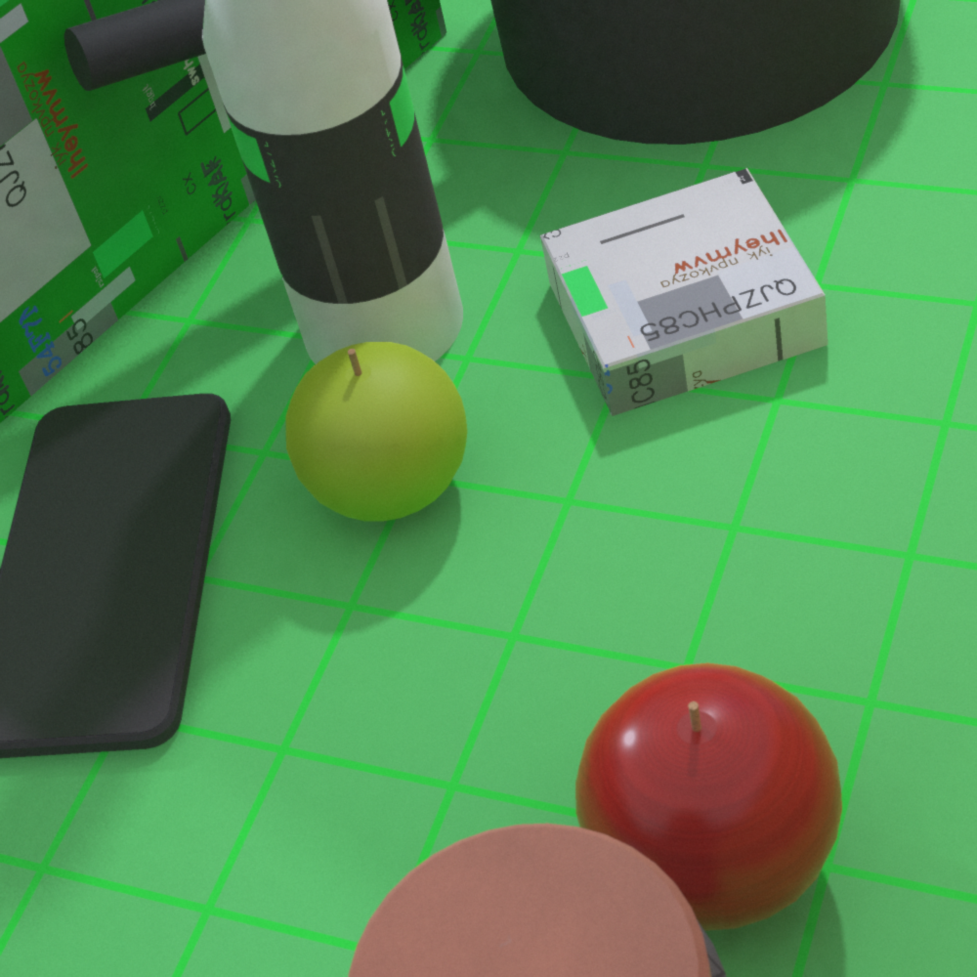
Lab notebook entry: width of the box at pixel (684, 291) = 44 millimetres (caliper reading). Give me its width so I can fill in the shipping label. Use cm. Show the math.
Actual span ~ 4.4 cm, as given
There's nothing to calculate: the width is 4.4 cm.
